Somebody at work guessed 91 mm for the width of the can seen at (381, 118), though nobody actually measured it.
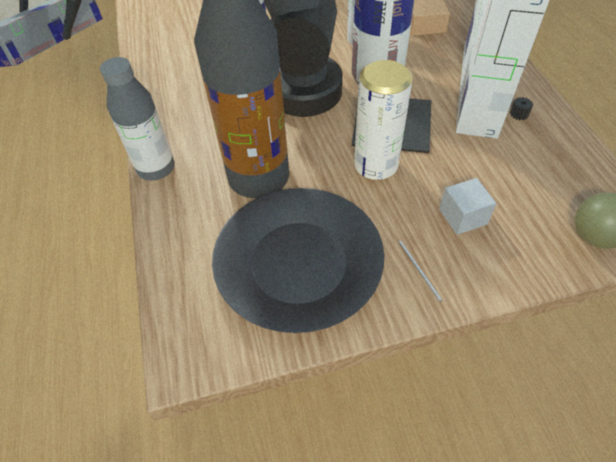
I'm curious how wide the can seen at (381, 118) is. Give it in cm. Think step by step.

Distance ≈ 52.8 cm
Endpoints: (357, 116), (404, 123)
Apparent span = √((404 − 357)² + (123 − 116)²) = 48 px
Focal length ≈ 500 px
True span = distance × apparent span / focal length = 52.8 × 48 / 500 = 5.1 cm
